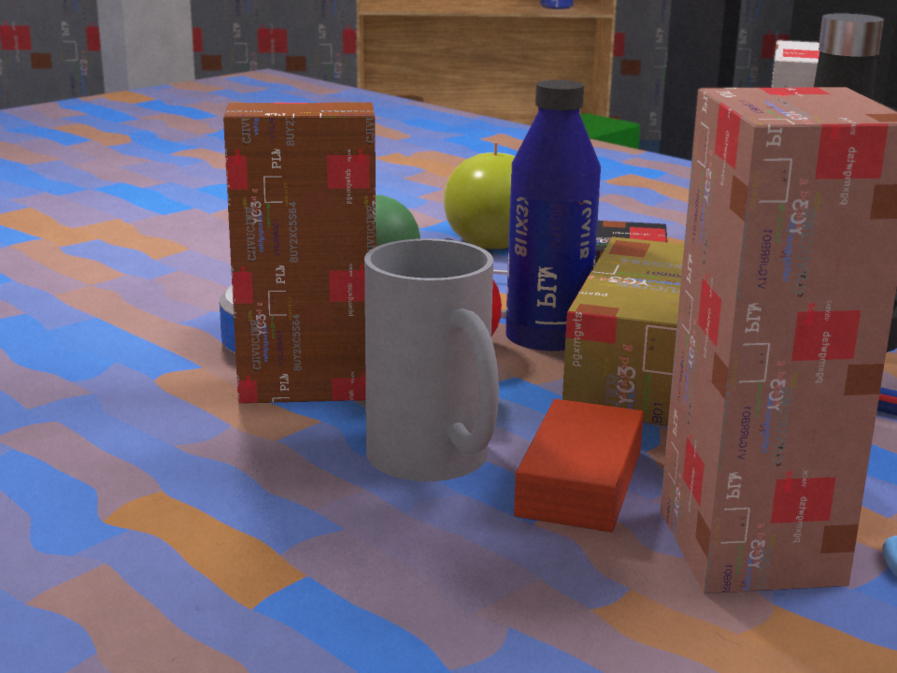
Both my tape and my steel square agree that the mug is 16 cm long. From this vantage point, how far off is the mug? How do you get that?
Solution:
True size ≈ 16.0 cm (given)
Endpoints: (430, 238), (433, 480)
Size in the image = √((433 - 430)² + (480 - 238)²) = 242 px
Focal length ≈ 1270 px
Depth = focal length · true size / size in the image = 1270 · 16.0 / 242 = 84.0 cm
